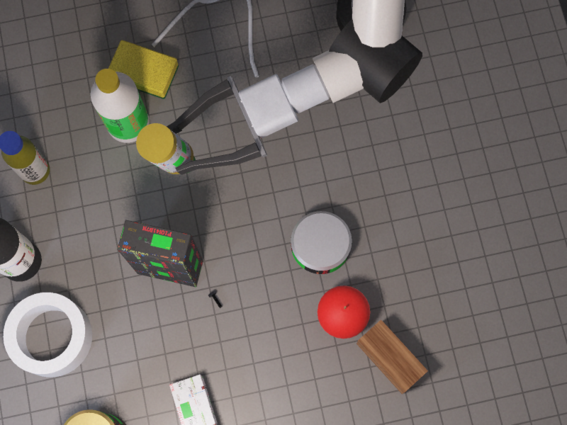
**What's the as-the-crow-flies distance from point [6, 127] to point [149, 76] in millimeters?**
about 226 millimeters

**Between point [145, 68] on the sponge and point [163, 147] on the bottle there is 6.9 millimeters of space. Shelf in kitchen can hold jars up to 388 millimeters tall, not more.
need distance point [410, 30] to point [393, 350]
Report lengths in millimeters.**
about 491 millimeters

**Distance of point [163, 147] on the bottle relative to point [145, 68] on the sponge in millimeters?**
I think there's been a mix-up: it looks like 327 millimeters, not 6.9 millimeters.

